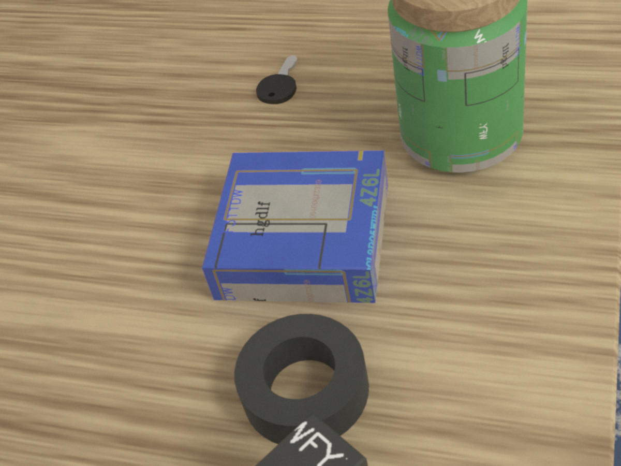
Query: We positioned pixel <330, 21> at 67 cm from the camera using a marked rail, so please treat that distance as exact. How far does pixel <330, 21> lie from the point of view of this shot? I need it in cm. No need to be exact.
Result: 67 cm
